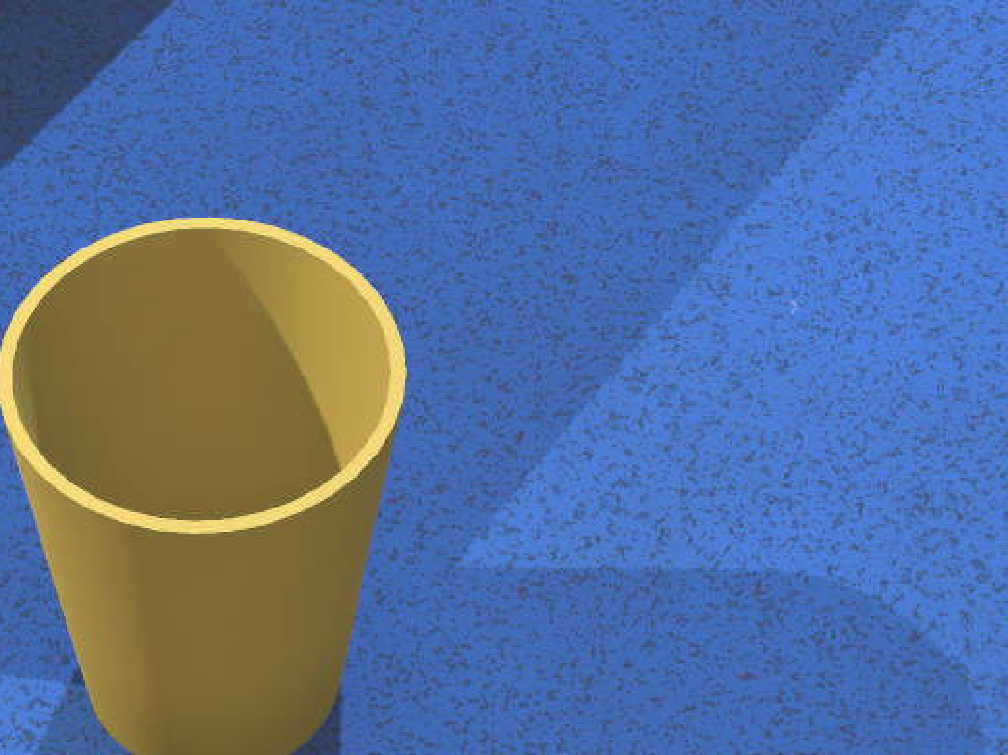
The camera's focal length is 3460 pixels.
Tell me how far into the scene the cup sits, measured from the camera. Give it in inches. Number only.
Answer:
30
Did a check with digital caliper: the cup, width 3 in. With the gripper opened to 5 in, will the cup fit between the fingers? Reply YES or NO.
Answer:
YES.
